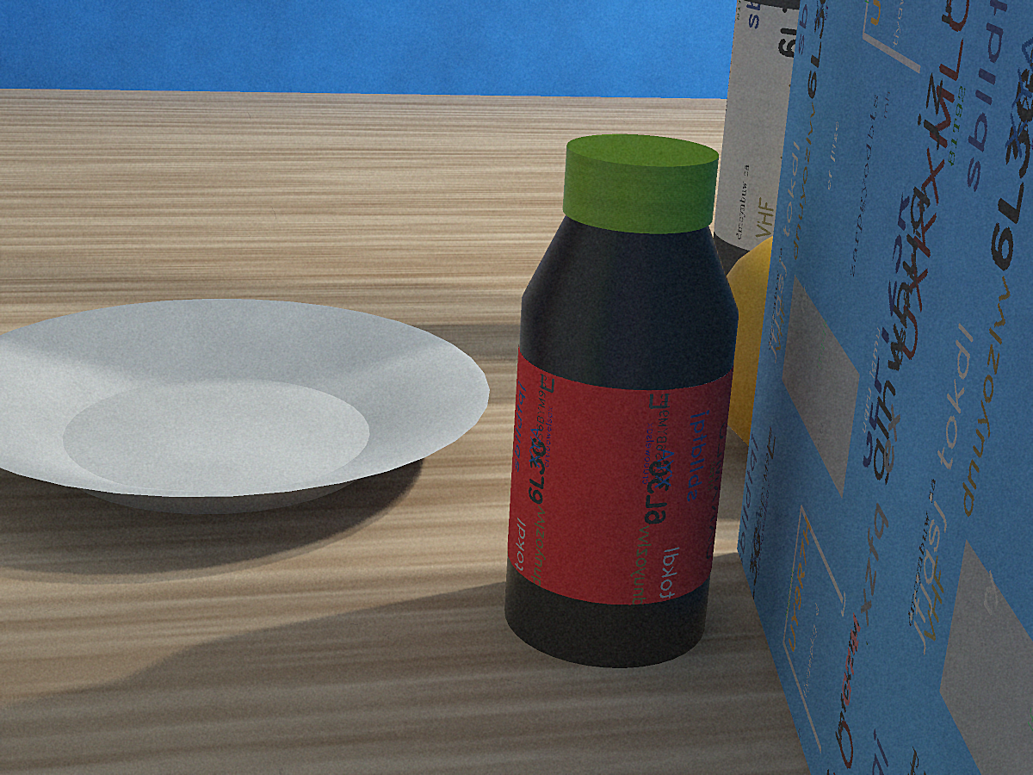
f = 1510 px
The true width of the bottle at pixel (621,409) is 4 centimeters.
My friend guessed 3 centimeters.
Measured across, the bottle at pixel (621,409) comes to 4 centimeters.
